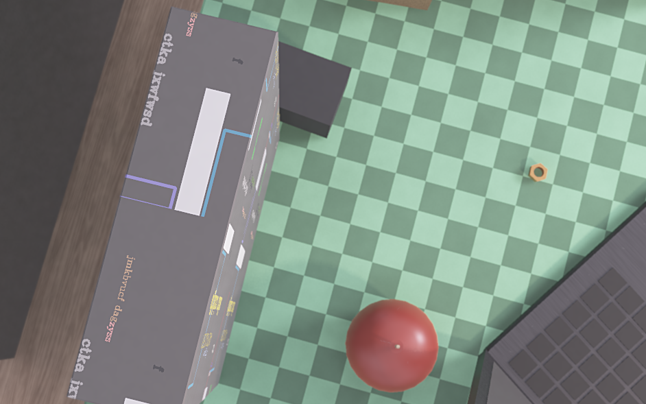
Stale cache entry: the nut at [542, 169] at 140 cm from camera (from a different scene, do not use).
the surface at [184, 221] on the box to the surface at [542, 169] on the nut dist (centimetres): 39
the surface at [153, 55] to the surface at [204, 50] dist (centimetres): 128
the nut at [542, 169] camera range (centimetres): 79
